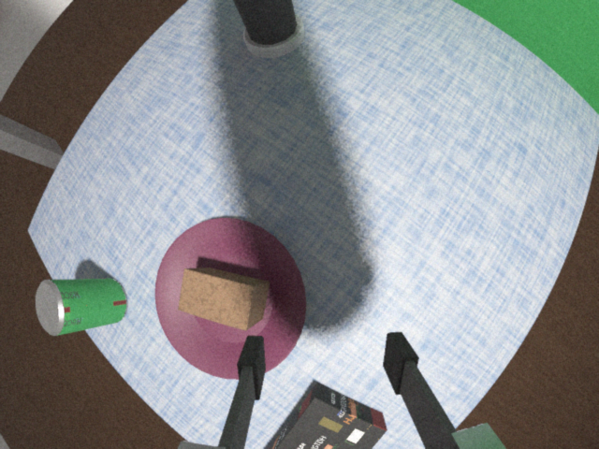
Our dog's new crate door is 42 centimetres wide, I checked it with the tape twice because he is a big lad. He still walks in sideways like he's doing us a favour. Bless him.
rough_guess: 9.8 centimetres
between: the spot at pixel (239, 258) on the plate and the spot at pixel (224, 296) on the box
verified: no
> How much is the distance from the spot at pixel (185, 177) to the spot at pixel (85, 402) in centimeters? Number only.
211.5
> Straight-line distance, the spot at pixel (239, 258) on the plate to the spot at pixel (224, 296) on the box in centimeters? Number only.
7.4
